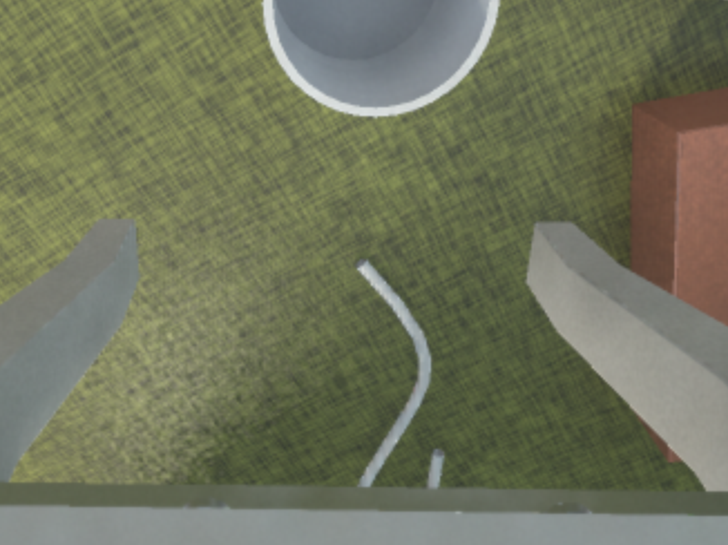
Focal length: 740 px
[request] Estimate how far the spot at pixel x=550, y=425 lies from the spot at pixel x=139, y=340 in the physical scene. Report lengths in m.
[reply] 0.218 m
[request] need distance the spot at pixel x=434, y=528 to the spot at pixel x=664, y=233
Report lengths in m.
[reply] 0.286 m
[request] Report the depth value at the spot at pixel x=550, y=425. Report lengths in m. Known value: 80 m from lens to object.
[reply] It looks closer to 0.411 m, so I'd double-check that 80 m.
